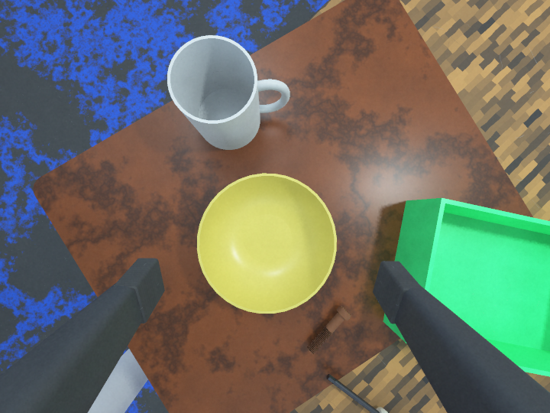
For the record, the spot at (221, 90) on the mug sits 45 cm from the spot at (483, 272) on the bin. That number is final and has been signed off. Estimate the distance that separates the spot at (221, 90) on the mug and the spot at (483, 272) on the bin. 45 cm
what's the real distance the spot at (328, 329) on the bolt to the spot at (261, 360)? 10.2 cm
